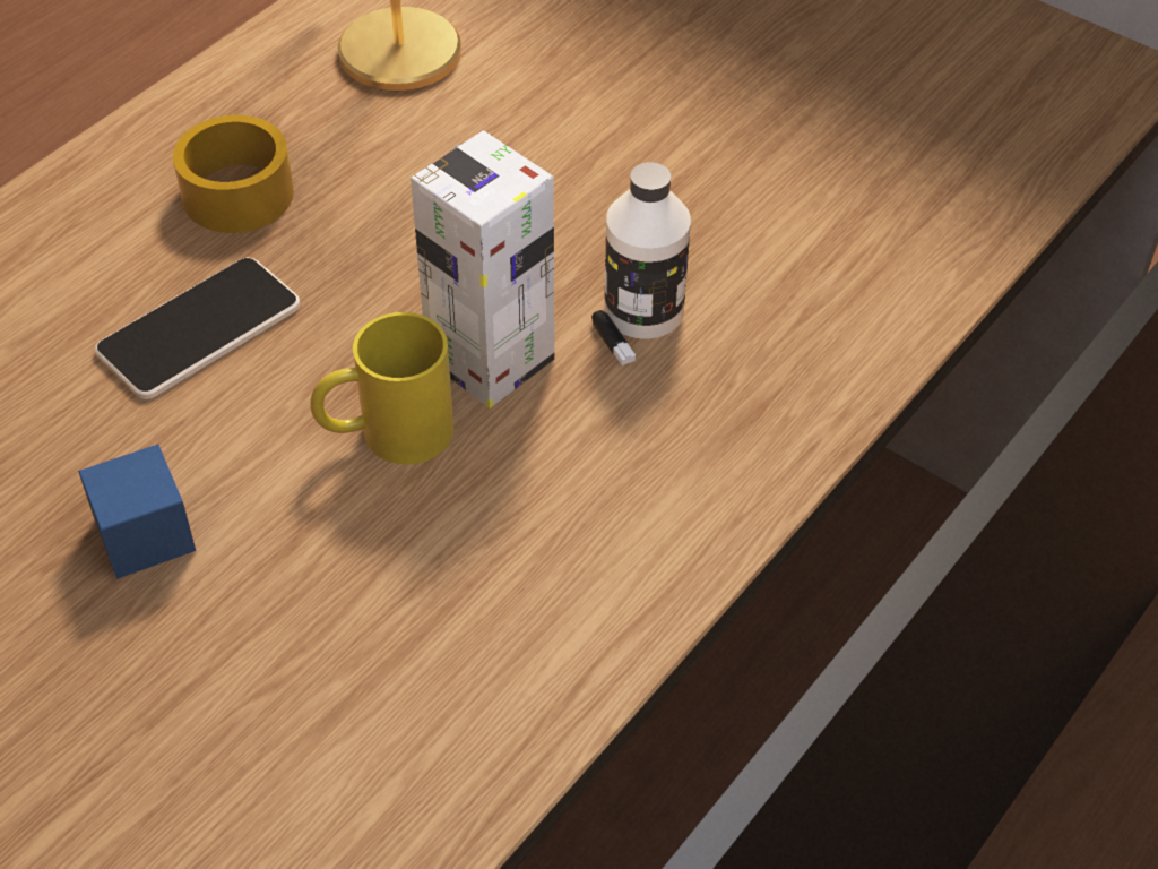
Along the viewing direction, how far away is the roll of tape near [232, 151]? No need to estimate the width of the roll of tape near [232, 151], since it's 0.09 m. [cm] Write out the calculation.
Actual size = 9.0 cm, as given
Endpoints: (177, 182), (289, 165)
Size in the image = sqrt((289 - 177)**2 + (182 - 165)**2) = 113 px
Focal length ~ 1760 px
Depth = focal length * actual size / size in the image = 1760 * 9.0 / 113 = 140.2 cm
